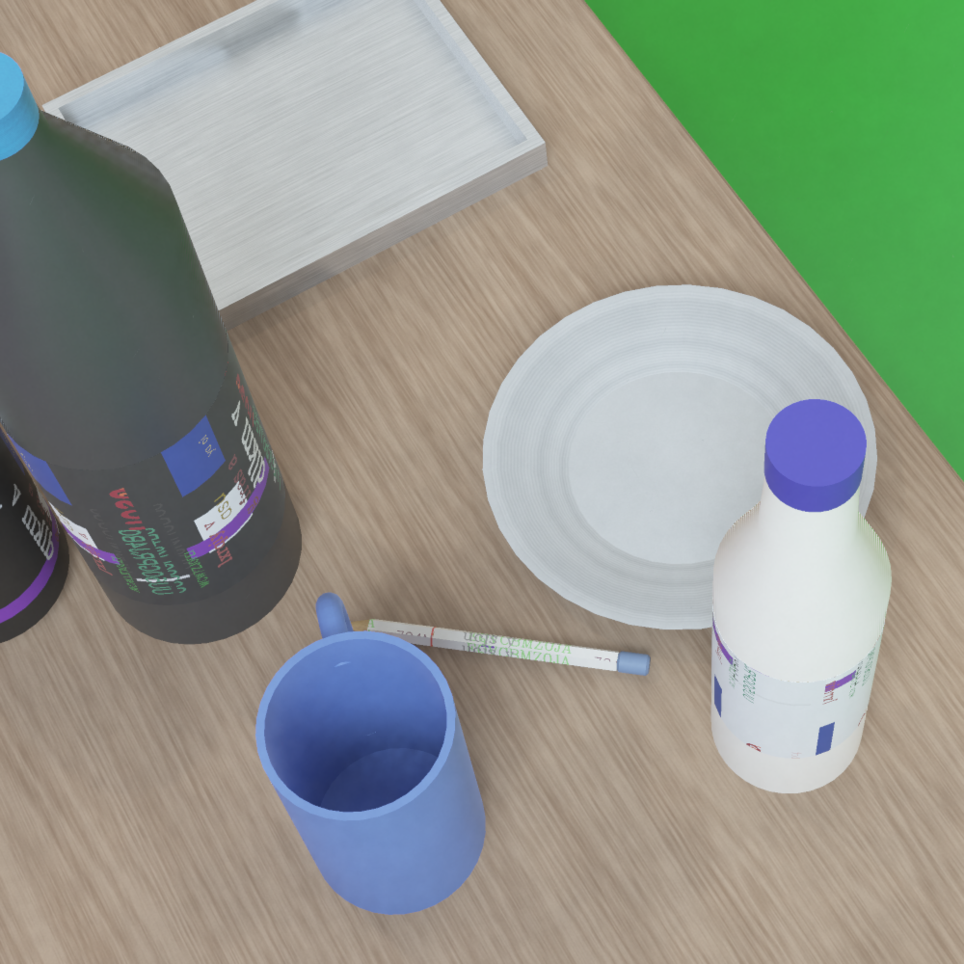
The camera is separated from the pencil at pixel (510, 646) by 83 cm.
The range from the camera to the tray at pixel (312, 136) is 96.9 cm.
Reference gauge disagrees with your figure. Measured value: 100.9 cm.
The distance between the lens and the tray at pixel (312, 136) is 100.9 cm.
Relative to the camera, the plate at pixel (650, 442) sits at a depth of 90.9 cm.
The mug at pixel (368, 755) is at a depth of 85.2 cm.
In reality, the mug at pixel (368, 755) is 7 cm wide.
